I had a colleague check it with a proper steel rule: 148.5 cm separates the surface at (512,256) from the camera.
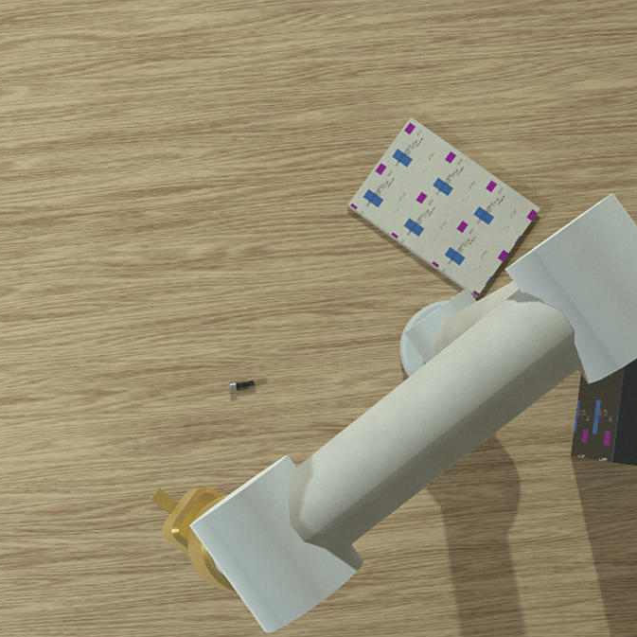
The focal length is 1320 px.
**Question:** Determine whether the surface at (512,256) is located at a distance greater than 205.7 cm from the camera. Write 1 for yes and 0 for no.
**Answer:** 0

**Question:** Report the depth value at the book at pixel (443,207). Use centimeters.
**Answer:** 147.7 cm

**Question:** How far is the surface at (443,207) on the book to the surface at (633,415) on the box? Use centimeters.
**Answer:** 33 cm

